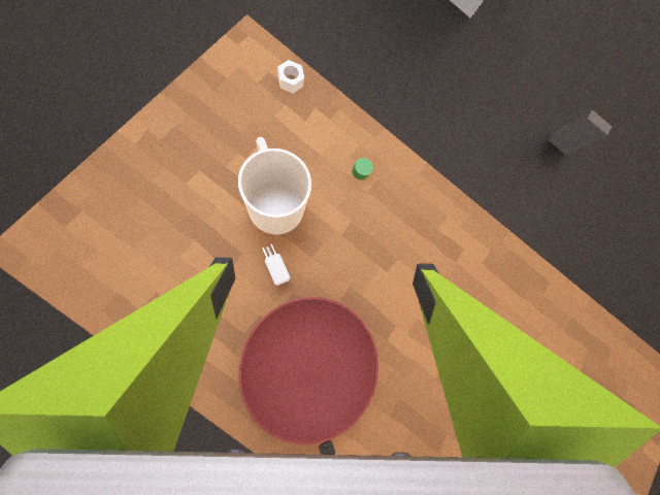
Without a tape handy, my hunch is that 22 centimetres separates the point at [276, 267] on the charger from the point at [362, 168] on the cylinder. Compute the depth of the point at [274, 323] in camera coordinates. 39.5 centimetres
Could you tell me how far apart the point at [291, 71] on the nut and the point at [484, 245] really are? 44.2 centimetres
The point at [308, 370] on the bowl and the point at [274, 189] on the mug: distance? 27.6 centimetres
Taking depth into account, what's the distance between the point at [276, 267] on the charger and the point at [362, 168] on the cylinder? 20.8 centimetres
